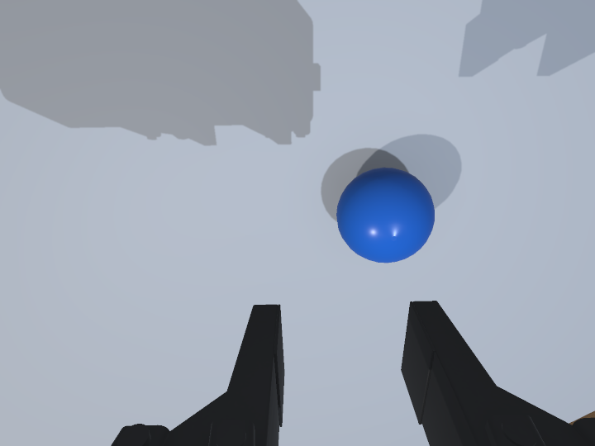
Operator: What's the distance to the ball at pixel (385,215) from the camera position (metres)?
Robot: 0.18 m.
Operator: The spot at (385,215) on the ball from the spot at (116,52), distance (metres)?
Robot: 0.178 m.
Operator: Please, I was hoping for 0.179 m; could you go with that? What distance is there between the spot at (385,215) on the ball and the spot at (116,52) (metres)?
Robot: 0.178 m.
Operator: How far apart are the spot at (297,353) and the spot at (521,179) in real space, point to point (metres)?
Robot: 0.217 m.
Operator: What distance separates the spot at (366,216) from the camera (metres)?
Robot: 0.184 m.
